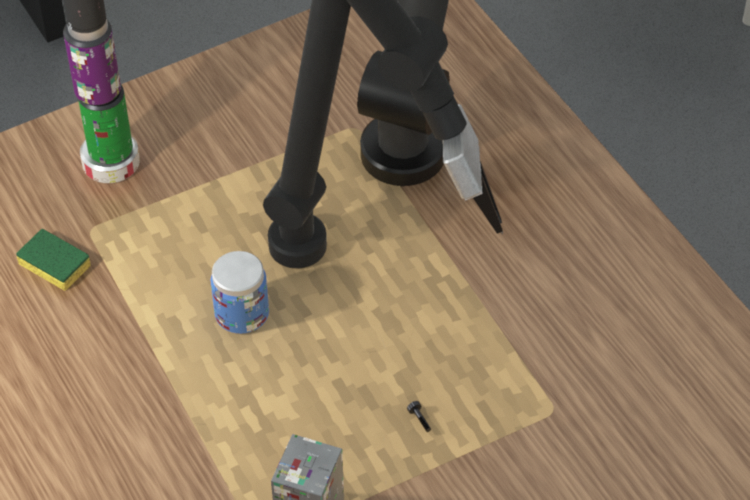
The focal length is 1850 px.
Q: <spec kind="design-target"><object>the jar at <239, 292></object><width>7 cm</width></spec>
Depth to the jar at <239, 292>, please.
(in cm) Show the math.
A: Actual span ~ 7.3 cm
Opposite edges: (212, 294), (266, 289)
Apparent span = sqrt((266 - 212)**2 + (294 - 289)**2) = 54 px
Distance = focal length * actual span / apparent span = 1850 * 7.3 / 54 = 250.1 cm
